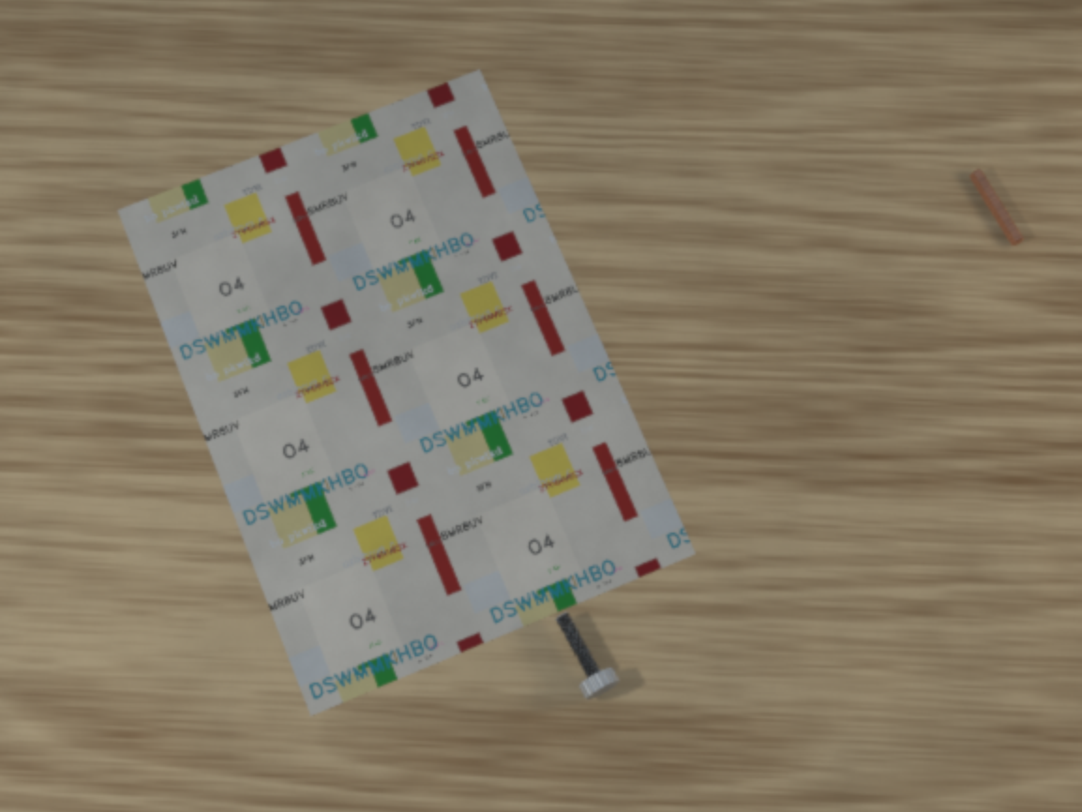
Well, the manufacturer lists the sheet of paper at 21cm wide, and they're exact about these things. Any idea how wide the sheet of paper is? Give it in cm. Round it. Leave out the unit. 21
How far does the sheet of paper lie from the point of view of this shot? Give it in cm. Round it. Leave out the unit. 106
